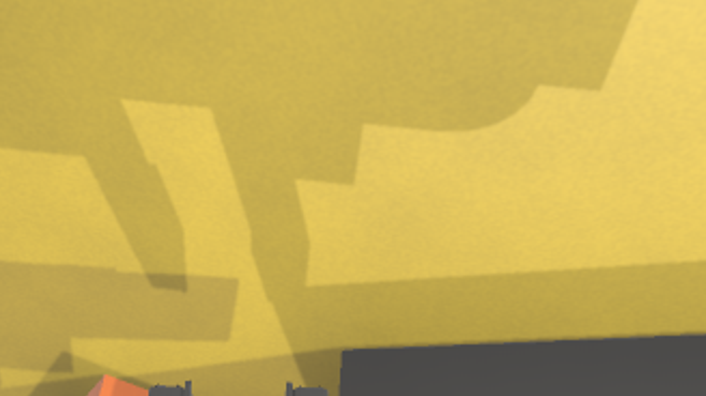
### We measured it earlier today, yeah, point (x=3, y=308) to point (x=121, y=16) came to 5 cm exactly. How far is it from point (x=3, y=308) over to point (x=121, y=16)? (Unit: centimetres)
5 cm

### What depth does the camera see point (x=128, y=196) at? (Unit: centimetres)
8.7 cm

